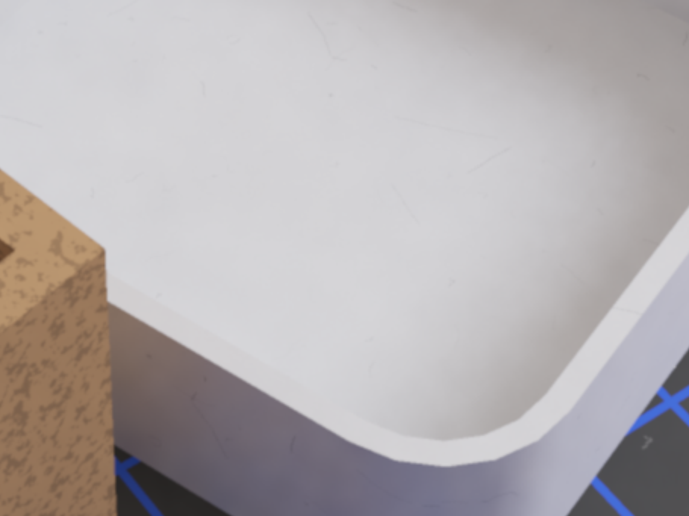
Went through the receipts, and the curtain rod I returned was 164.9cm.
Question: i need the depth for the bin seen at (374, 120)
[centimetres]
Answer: 61.5cm.

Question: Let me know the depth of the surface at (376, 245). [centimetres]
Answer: 59cm.

